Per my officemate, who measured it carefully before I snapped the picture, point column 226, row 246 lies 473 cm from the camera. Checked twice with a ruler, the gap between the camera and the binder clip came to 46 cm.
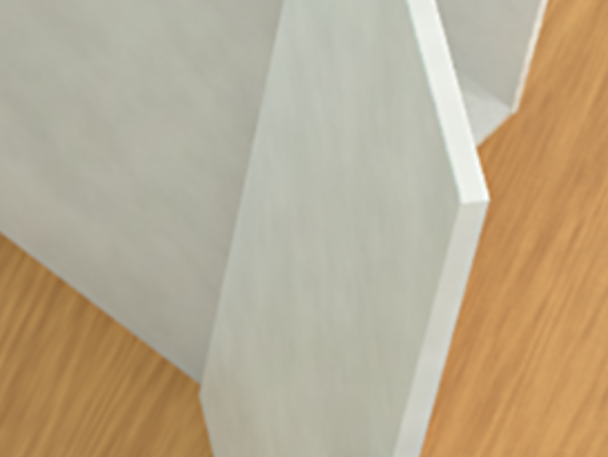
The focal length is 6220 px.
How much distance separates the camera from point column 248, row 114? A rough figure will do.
460 cm
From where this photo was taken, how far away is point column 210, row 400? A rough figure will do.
483 cm
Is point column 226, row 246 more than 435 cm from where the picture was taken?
yes
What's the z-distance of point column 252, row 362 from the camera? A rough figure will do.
467 cm
